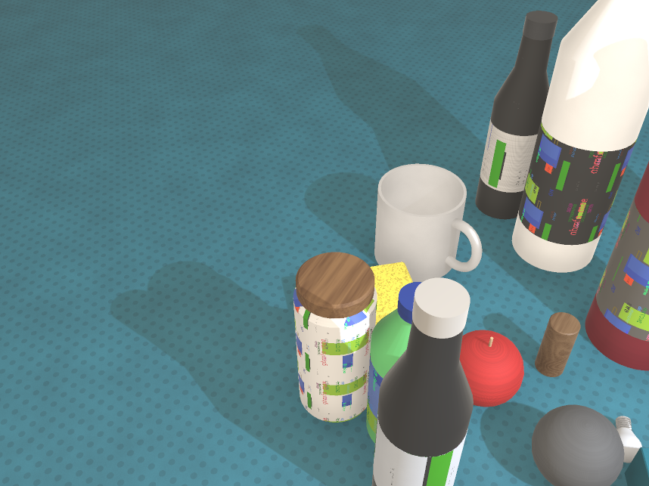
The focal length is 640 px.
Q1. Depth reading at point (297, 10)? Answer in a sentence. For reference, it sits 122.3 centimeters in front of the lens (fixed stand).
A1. It's 122.3 centimeters, as stated.

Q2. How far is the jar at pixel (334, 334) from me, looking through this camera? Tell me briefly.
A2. 46.8 centimeters from the camera.

